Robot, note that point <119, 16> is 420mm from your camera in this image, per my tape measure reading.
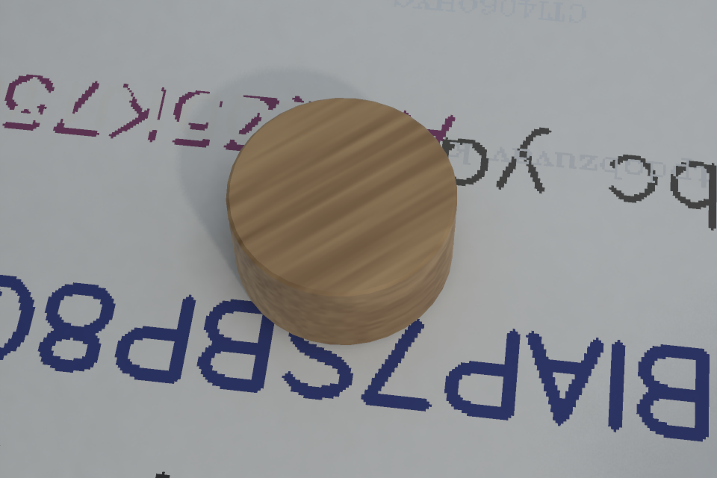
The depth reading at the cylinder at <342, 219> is 355mm.
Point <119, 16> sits 420mm from the camera.
